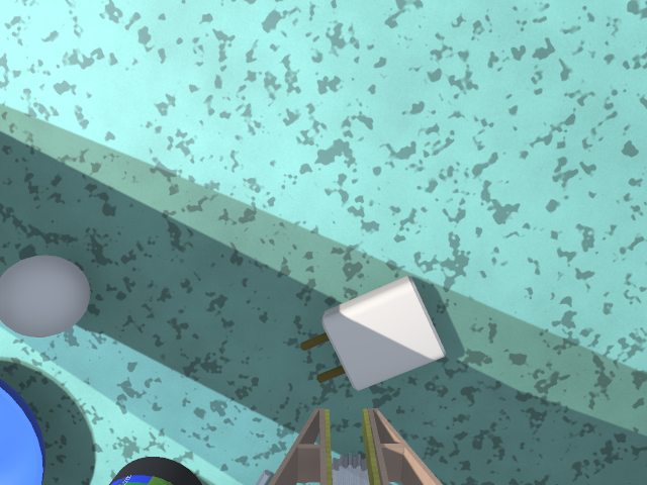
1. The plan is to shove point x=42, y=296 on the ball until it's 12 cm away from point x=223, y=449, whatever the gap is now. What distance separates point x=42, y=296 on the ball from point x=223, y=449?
12.5 cm
